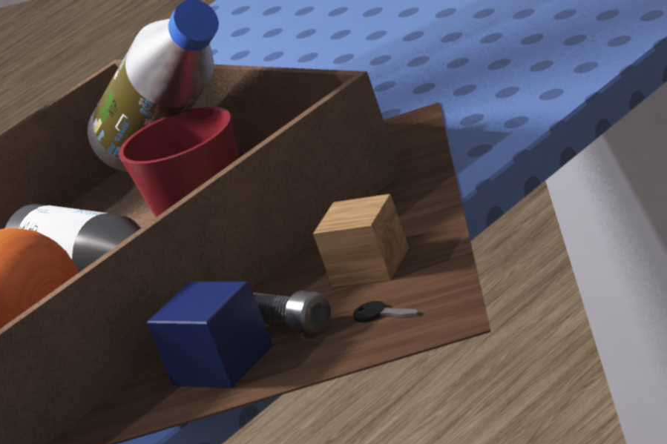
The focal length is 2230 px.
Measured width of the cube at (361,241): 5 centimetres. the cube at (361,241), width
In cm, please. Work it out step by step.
Physical span ~ 5.0 cm (as stated)
So the width is 5.0 cm.
